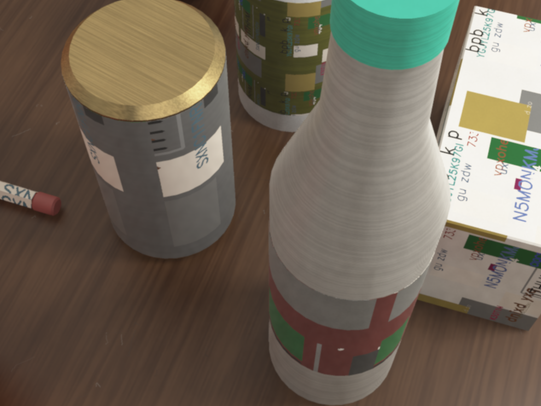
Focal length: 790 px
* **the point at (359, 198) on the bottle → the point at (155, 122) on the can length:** 4.2 inches
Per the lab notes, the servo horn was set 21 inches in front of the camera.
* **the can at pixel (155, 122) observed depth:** 12 inches
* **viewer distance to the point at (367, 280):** 10 inches
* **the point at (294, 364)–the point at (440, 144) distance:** 4.5 inches
